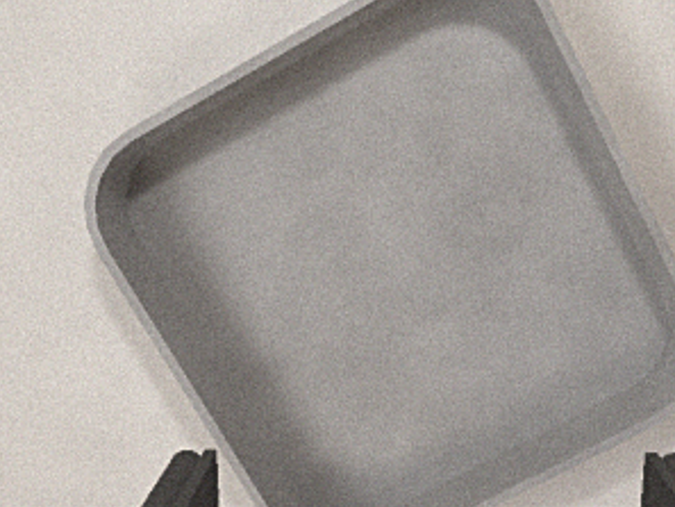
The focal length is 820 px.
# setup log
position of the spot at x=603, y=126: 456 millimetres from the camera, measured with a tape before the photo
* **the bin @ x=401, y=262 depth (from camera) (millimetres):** 532
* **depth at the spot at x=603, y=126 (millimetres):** 456
